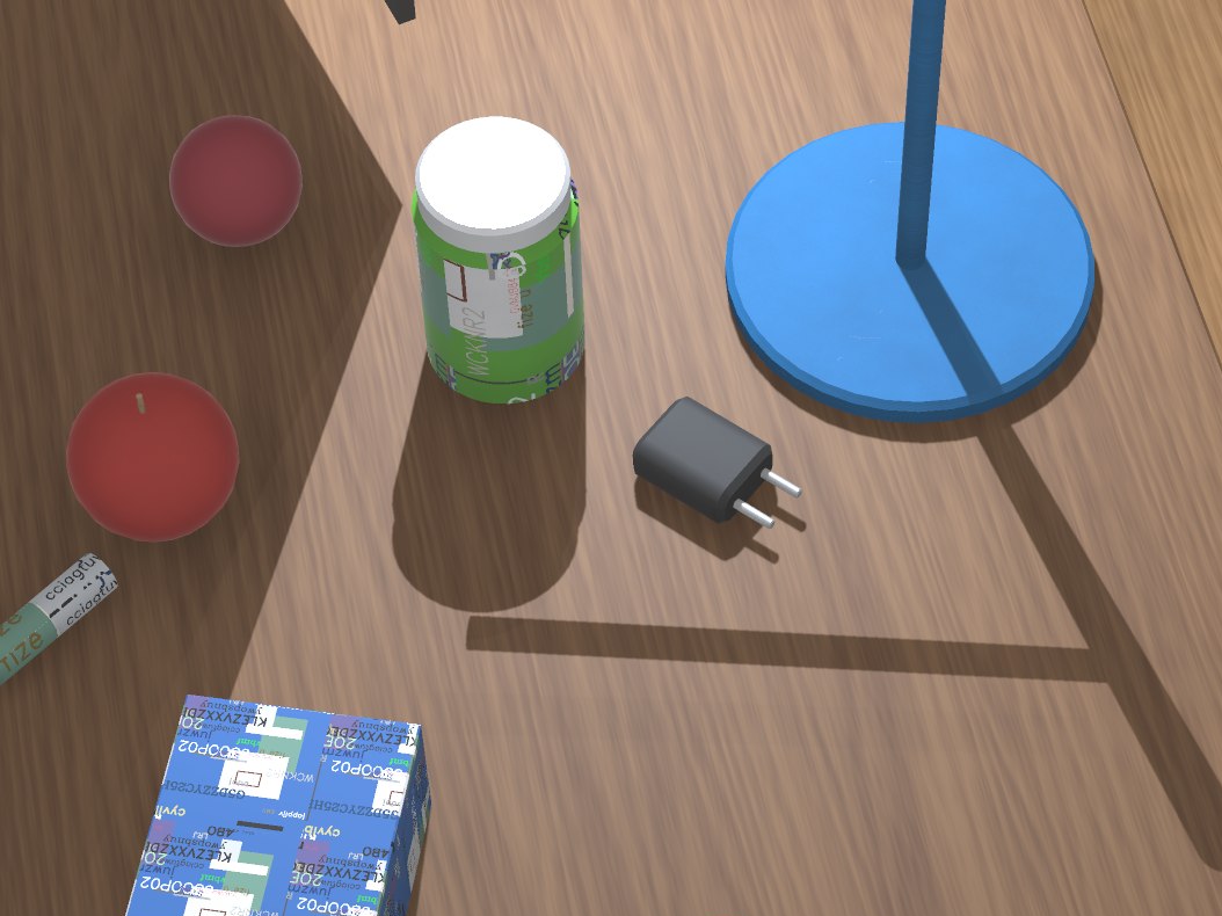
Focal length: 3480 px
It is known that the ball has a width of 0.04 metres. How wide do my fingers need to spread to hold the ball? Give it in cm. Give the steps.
True size = 4.0 cm (given)
So the width is 4.0 cm.
